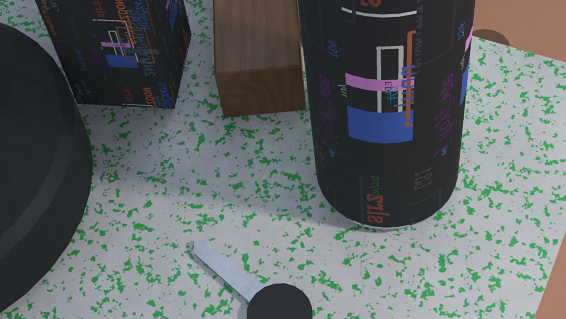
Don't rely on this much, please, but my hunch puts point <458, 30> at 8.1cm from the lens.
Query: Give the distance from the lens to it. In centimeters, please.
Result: About 29.4cm.
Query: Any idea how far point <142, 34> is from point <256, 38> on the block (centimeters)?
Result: About 4.5cm.
